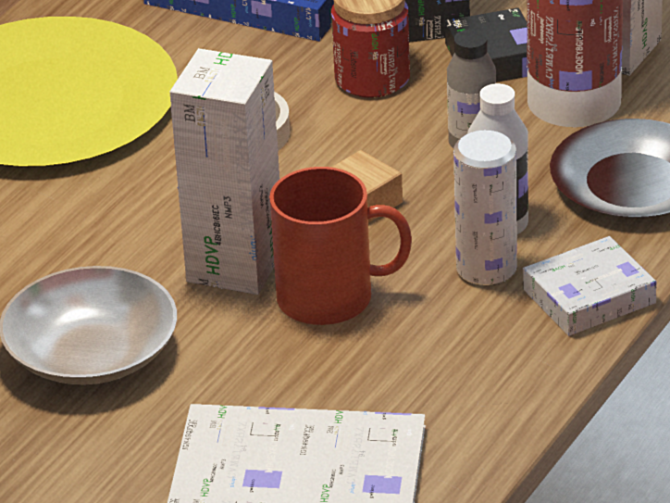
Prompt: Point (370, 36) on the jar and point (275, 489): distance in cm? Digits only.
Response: 57

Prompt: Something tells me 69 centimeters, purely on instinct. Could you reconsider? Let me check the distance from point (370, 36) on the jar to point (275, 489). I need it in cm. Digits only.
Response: 57

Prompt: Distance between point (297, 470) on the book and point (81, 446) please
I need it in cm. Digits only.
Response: 19

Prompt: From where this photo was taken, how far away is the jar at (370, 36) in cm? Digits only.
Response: 294

